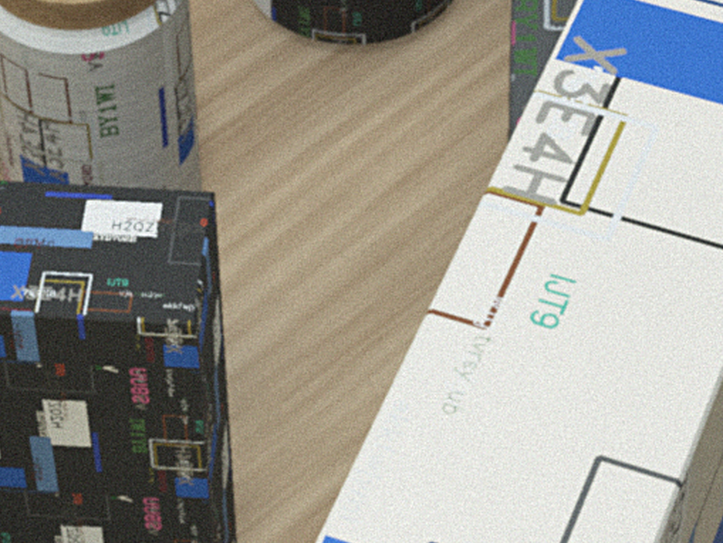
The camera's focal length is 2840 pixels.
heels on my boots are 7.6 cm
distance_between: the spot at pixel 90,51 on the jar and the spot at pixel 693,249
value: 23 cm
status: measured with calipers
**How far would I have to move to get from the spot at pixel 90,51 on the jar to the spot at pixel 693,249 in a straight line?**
23 cm

